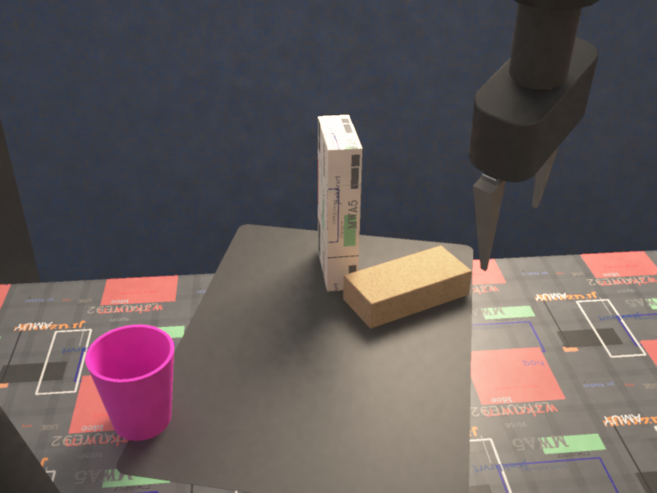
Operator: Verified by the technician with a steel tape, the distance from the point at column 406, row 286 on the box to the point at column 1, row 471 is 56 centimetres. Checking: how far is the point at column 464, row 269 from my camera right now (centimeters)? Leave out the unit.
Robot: 68.8
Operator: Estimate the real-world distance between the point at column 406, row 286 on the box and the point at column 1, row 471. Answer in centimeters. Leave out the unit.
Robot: 56
